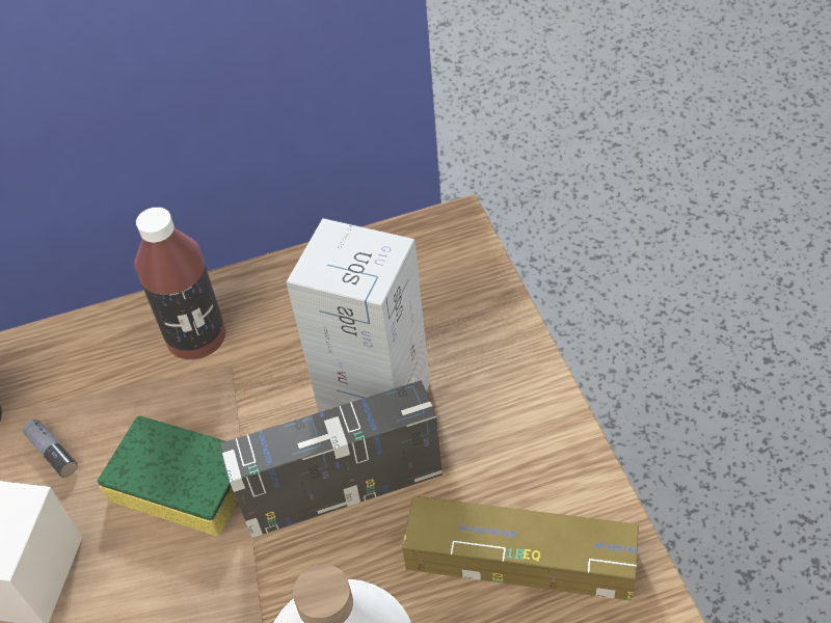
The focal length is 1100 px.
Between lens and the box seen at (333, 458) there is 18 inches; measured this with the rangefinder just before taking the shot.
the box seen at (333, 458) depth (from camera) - 18 inches
